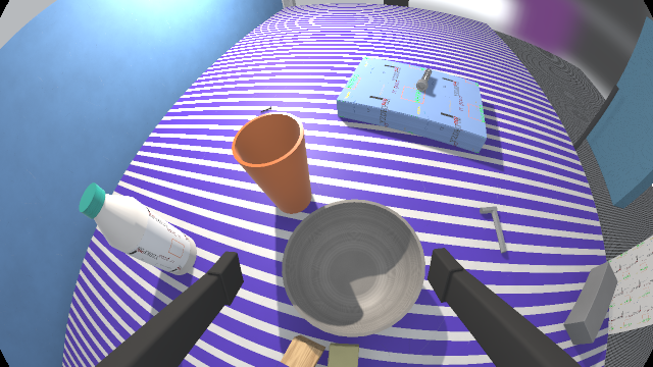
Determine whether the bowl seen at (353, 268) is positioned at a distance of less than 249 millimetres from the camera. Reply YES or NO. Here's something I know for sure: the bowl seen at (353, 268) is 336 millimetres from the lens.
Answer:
NO.
